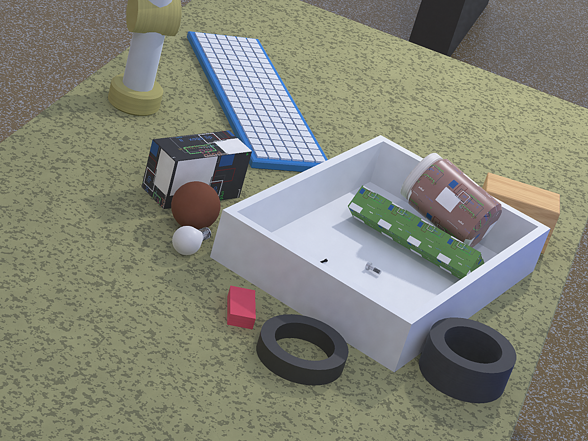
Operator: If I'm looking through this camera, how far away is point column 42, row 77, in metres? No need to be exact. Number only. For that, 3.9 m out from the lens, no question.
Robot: 3.9
